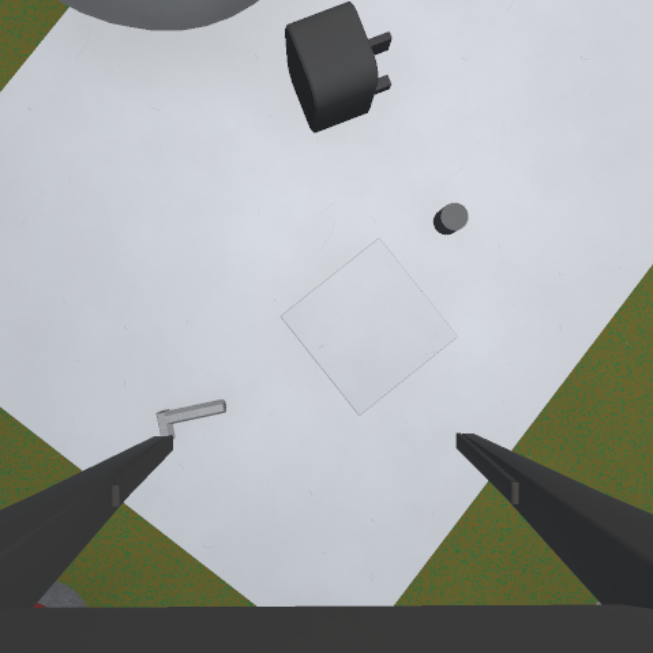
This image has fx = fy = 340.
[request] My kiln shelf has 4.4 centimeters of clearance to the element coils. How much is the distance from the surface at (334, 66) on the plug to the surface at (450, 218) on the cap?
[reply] It's about 10 centimeters.
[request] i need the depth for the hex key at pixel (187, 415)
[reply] That's 19.6 centimeters.
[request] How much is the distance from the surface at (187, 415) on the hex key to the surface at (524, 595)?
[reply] 23 centimeters
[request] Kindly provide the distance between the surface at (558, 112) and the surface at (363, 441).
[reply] I'd say 23.4 centimeters.
